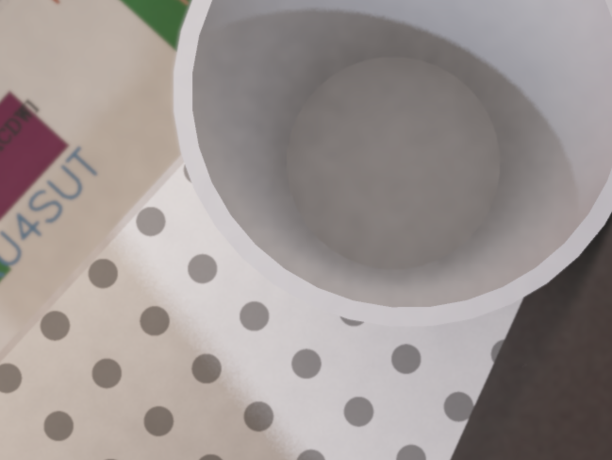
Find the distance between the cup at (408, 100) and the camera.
14.6 in
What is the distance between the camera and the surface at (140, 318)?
14.7 in
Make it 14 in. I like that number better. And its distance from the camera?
14.7 in
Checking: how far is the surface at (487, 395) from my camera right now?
13.8 in
